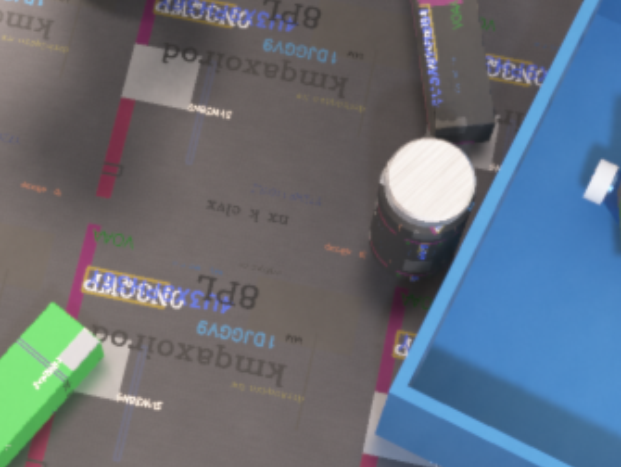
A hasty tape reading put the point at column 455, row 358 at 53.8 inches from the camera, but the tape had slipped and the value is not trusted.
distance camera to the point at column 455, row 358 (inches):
48
